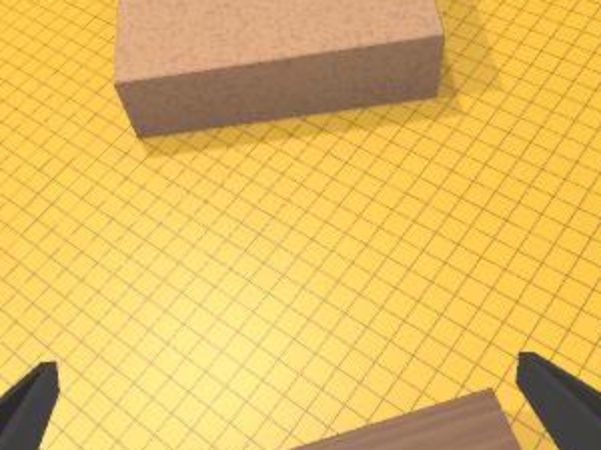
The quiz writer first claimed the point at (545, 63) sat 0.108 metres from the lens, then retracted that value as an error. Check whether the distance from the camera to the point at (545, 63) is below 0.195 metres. No
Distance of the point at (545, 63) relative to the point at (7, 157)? 0.249 metres
